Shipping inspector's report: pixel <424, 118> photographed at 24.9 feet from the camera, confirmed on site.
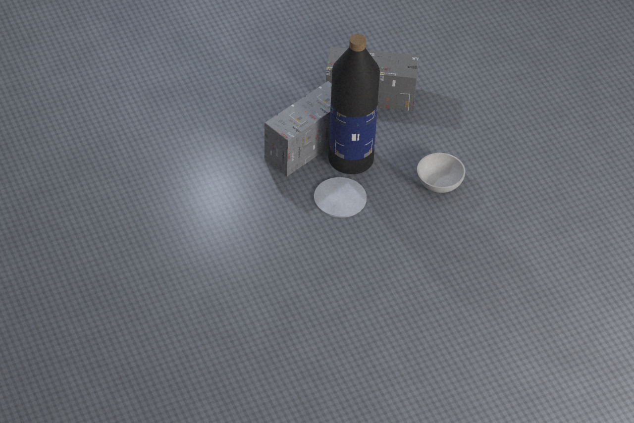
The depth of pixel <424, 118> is 24.9 feet.
